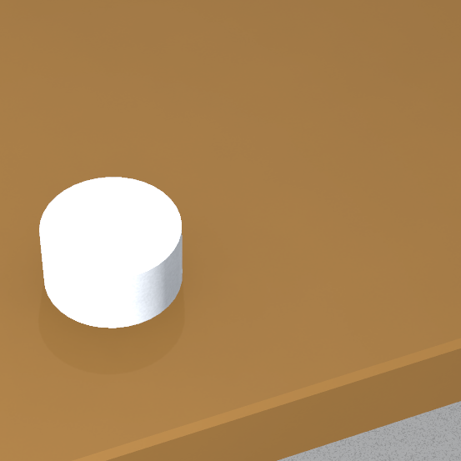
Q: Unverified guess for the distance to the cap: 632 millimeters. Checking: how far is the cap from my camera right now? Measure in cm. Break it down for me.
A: Actual span ≈ 4.0 cm
Endpoints: (41, 254), (180, 250)
Span in pixels = sqrt((180 - 41)^2 + (254 - 250)^2) = 139 px
Focal length ≈ 1710 px
Depth = focal length * actual span / span in pixels = 1710 * 4.0 / 139 = 49.2 cm
